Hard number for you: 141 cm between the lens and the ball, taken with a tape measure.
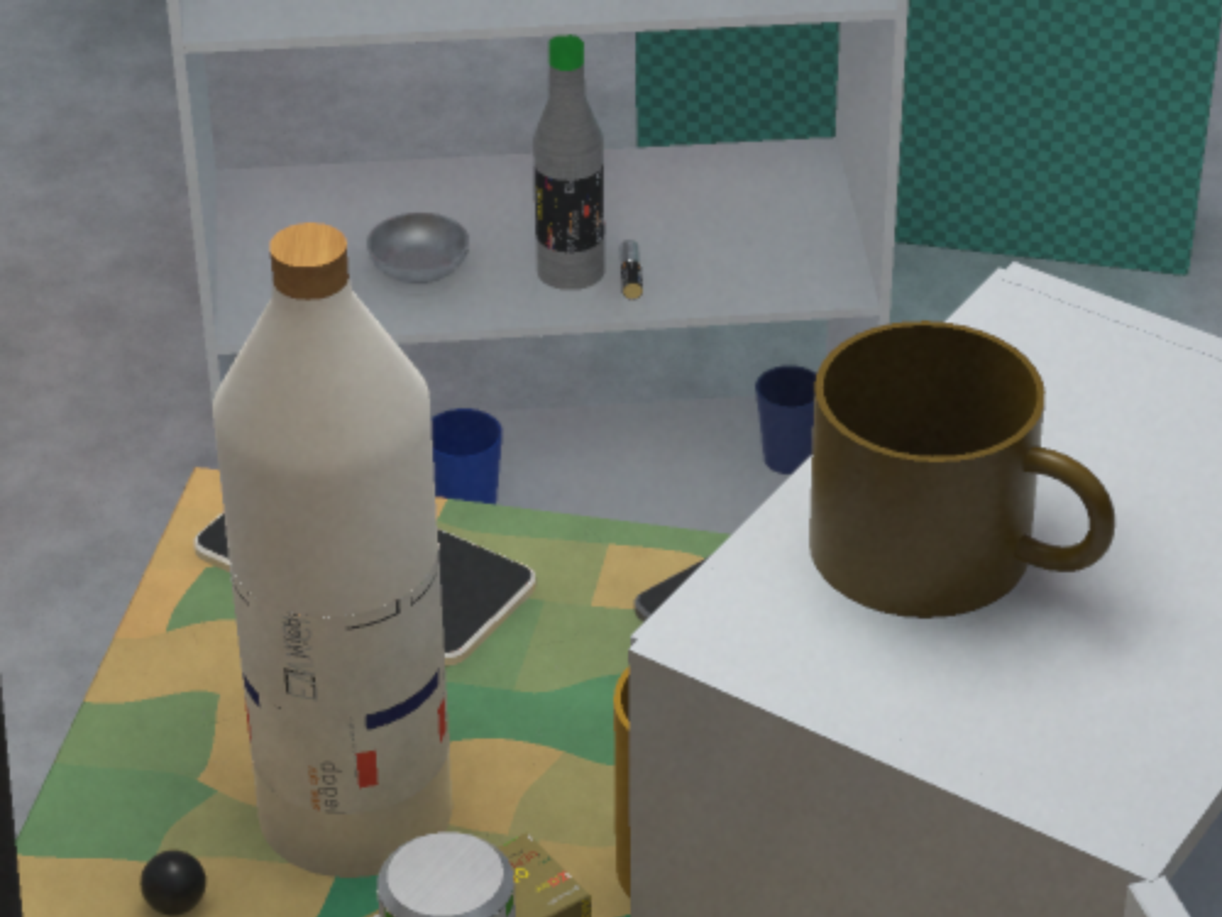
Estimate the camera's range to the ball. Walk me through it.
Depth ≈ 141.0 cm (from the question)
So the depth is 141.0 cm.
